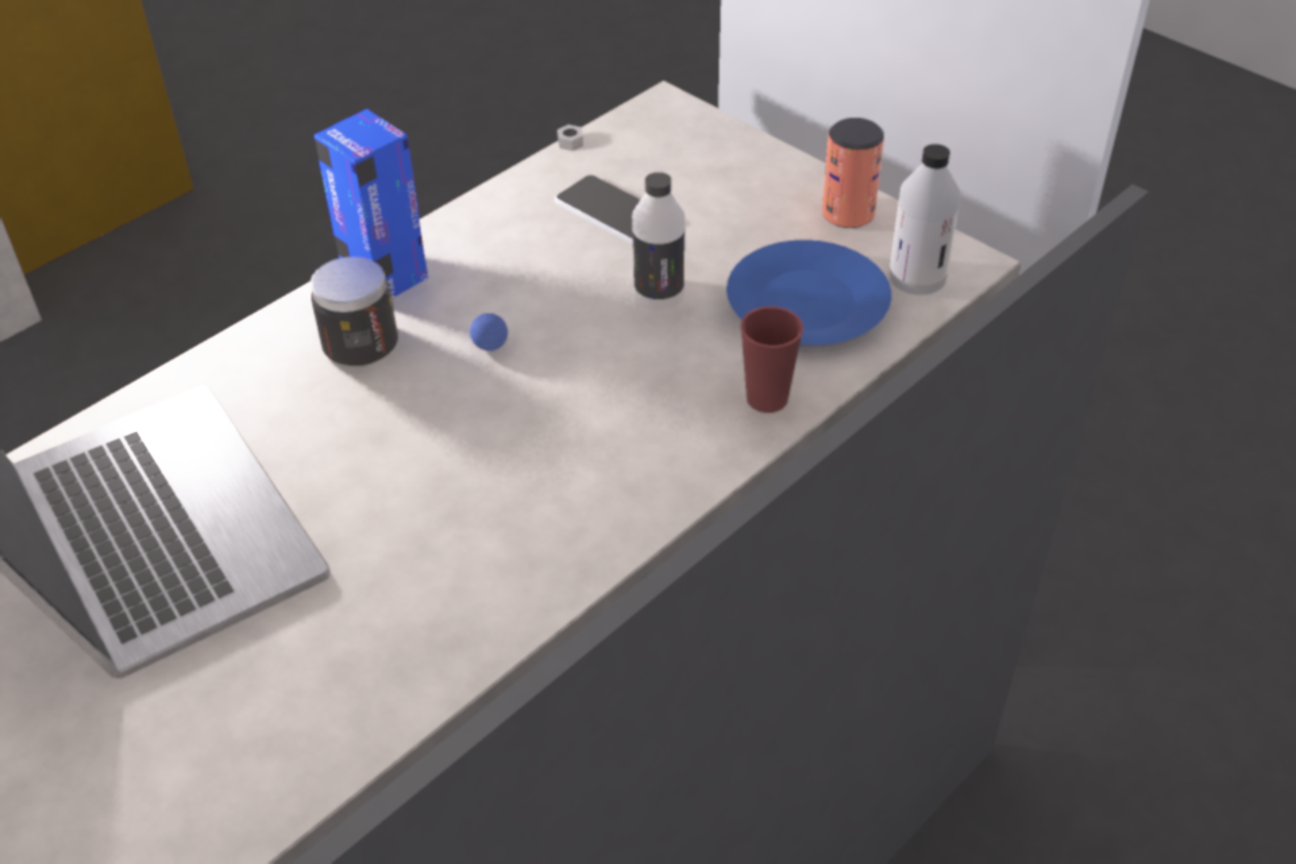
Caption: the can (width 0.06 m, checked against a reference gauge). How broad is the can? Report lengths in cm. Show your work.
Physical size: about 6.0 cm (given)
So the width is 6.0 cm.
